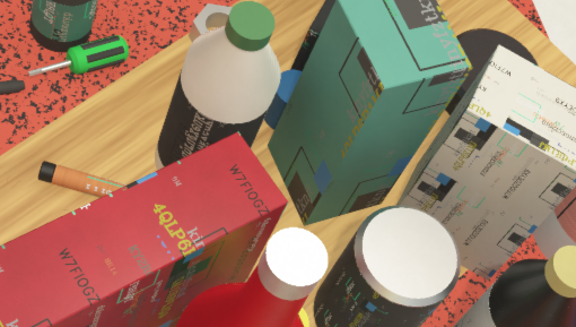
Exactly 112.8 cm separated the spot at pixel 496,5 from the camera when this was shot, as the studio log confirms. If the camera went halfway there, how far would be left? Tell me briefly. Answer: That would be 56.4 cm.
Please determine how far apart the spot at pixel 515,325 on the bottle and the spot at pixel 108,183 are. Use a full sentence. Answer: In the real scene, the spot at pixel 515,325 on the bottle and the spot at pixel 108,183 are separated by 30.5 cm, point to point.
